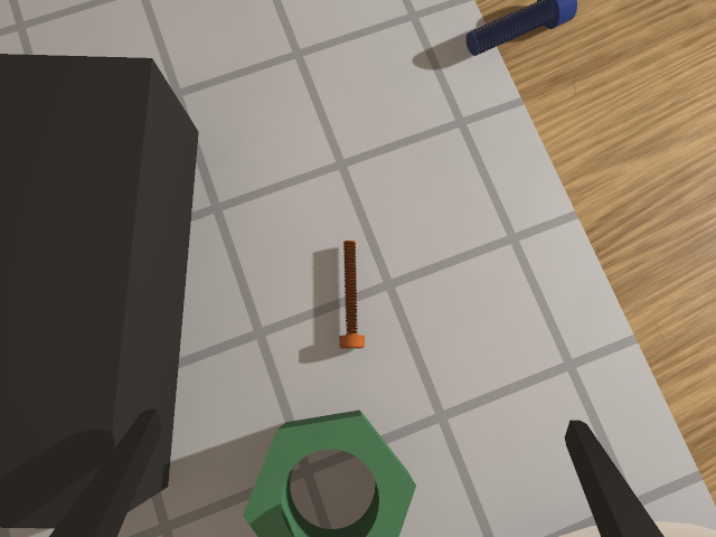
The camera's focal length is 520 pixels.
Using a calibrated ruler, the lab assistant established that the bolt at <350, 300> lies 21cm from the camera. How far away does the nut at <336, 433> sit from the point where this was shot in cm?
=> 18.1cm
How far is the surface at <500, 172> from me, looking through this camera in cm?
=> 23cm
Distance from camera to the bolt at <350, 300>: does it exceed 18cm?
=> Yes
